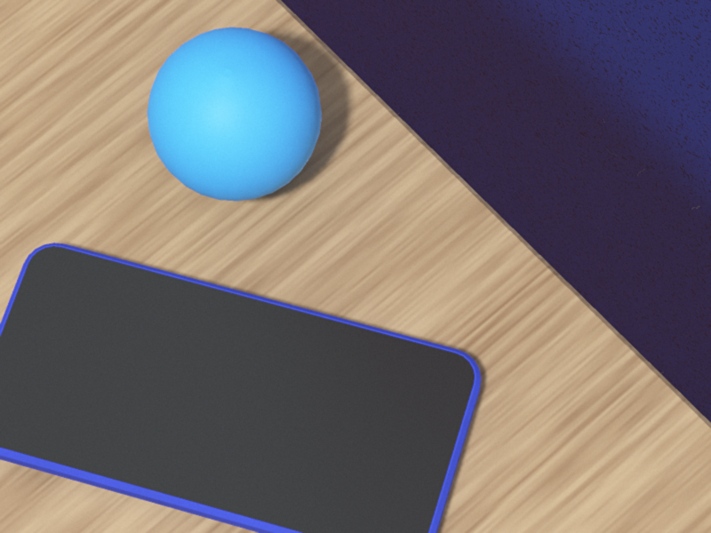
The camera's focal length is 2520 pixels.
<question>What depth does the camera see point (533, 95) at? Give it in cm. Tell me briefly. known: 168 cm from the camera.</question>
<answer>168 cm from the camera.</answer>
